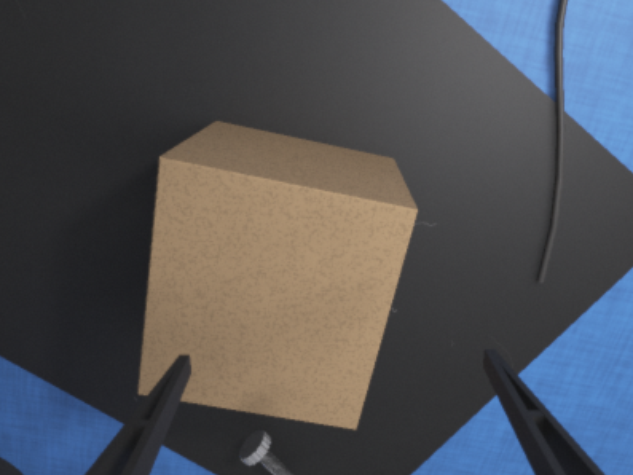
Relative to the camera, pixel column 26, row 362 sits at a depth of 0.36 m.
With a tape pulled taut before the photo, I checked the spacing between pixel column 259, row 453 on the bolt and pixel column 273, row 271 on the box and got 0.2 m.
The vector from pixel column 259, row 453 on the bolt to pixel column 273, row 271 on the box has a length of 0.2 m.
